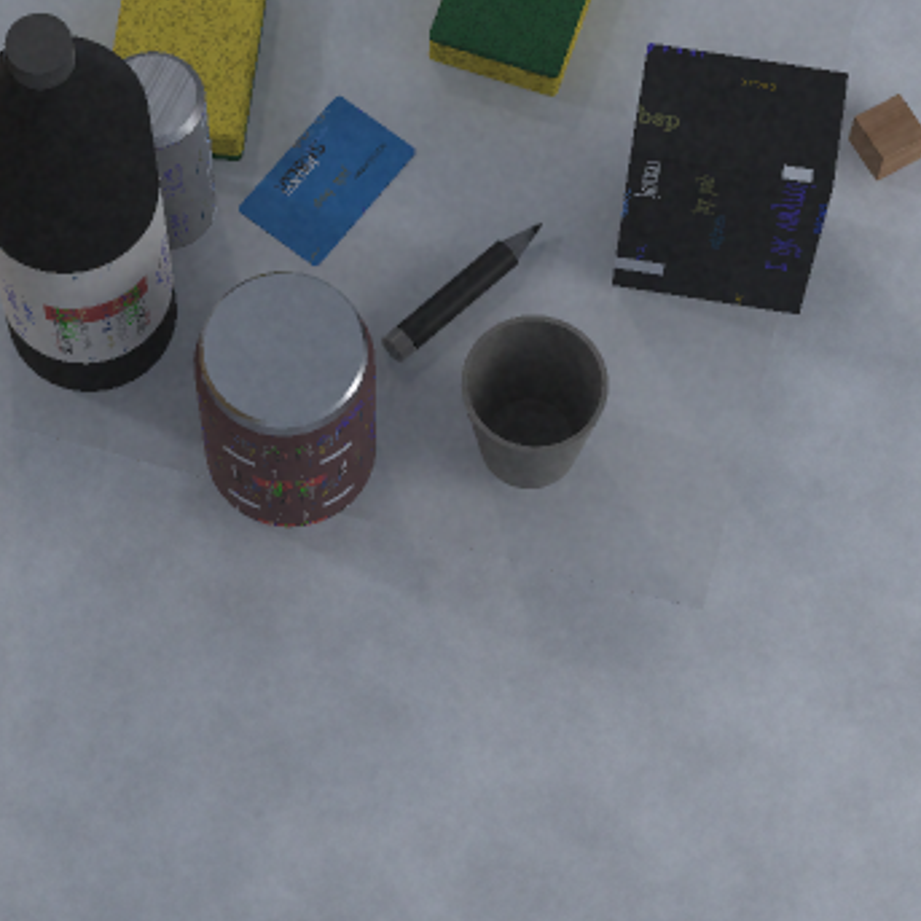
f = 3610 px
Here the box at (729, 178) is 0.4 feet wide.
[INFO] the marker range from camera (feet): 7.6
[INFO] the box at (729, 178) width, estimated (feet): 0.4
